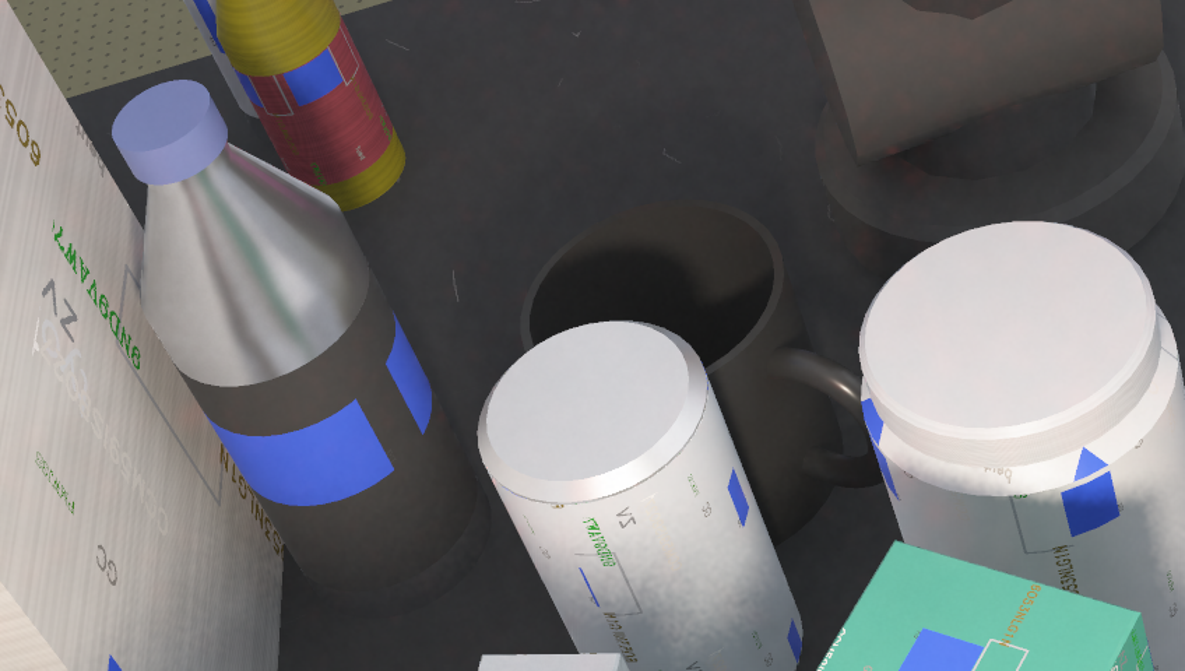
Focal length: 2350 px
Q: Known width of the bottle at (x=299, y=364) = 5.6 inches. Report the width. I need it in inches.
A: The answer is 5.6 inches.
